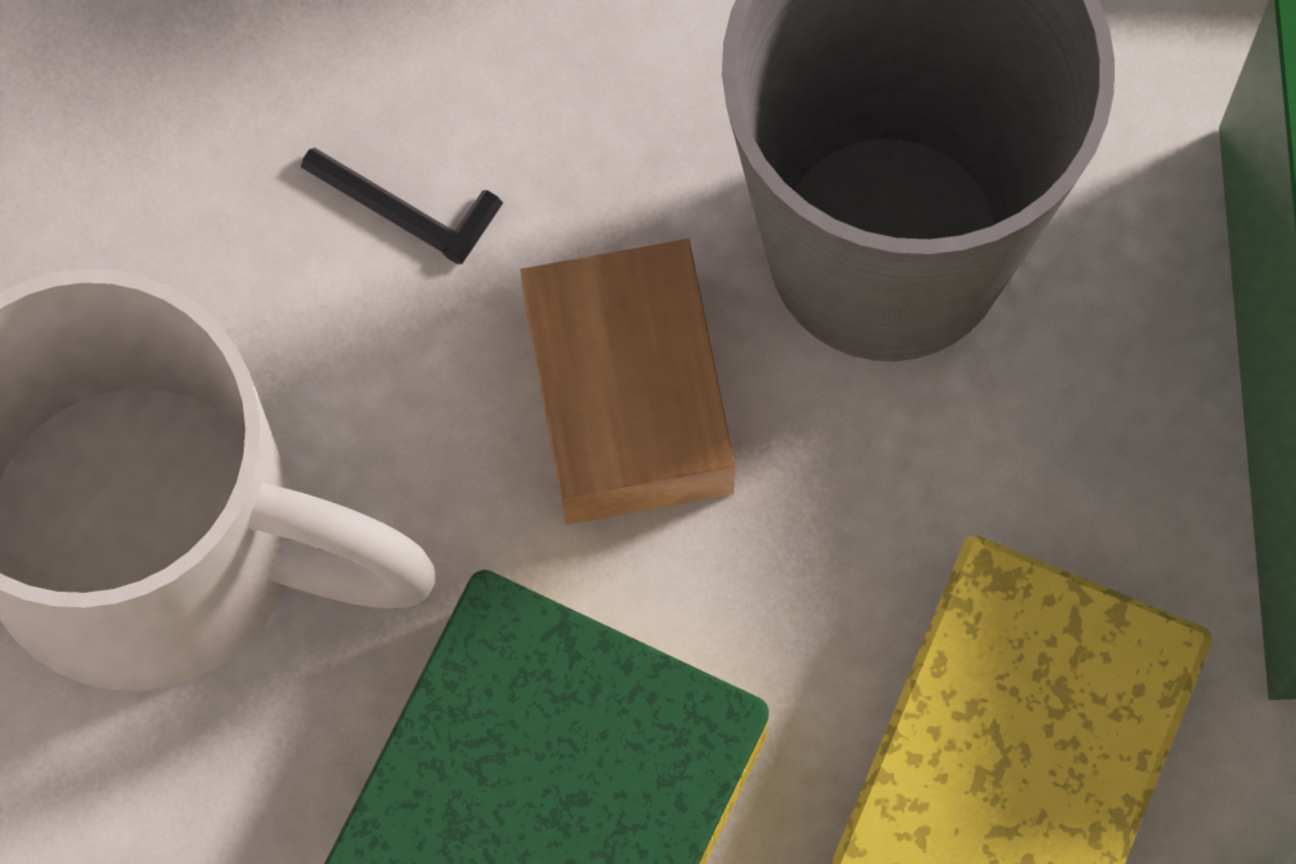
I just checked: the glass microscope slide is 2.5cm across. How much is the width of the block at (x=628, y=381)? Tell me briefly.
3.8cm or so.
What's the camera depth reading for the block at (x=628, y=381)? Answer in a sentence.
The depth is 84.4cm.
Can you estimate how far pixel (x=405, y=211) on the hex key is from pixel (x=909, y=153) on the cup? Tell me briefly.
~11.5cm
